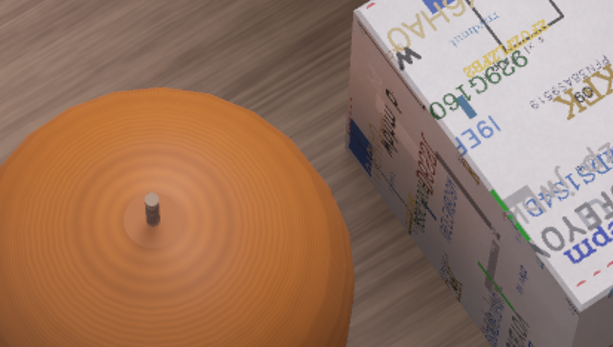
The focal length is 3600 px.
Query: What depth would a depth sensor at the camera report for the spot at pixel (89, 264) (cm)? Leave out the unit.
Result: 64.2
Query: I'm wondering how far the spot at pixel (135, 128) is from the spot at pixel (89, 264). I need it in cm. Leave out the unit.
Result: 2.9
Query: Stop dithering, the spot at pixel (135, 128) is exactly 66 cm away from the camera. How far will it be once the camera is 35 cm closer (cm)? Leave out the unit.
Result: 31
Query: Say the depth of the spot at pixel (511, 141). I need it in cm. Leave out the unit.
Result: 65.5
